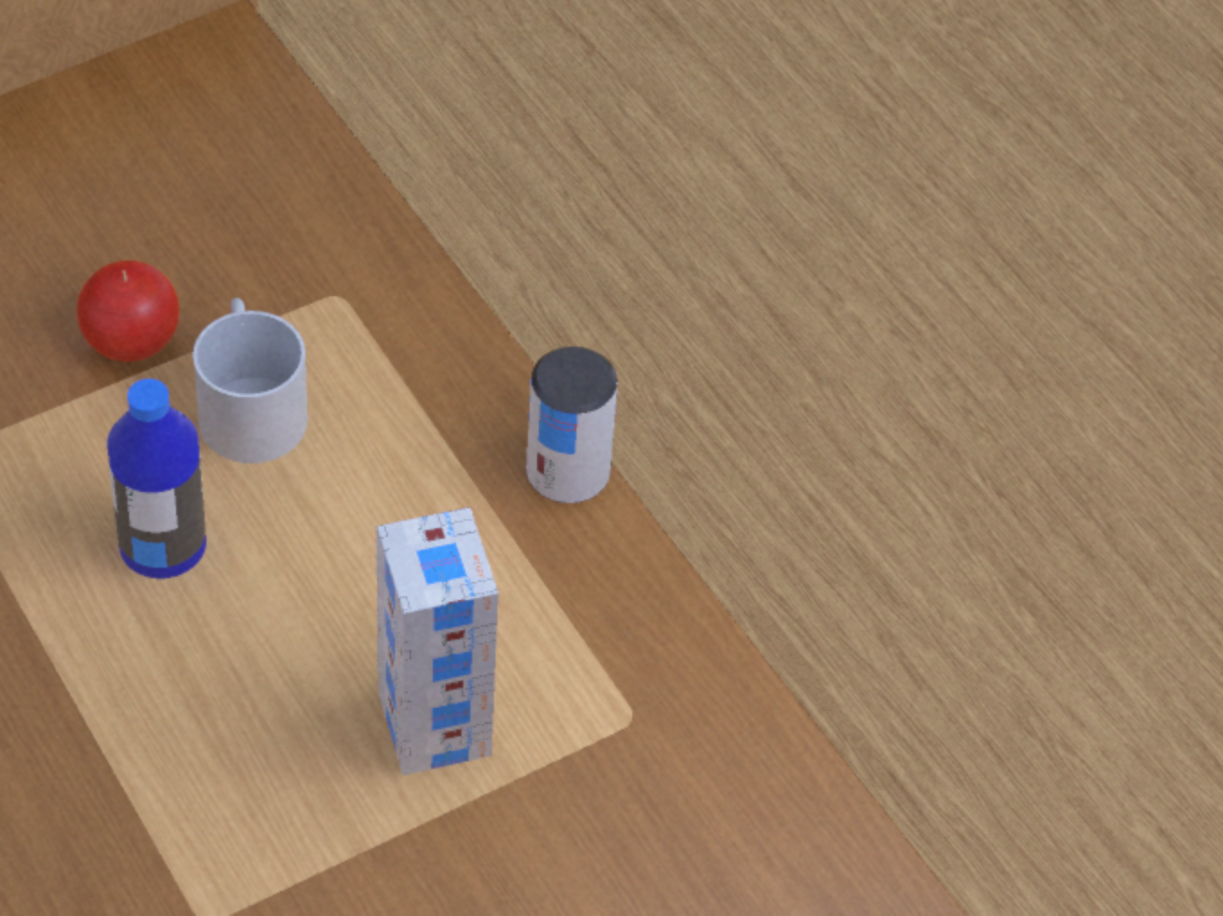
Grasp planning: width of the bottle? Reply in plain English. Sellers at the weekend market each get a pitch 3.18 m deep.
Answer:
My estimate is 0.07 m.
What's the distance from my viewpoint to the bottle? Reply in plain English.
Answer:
Close to 2.33 m.
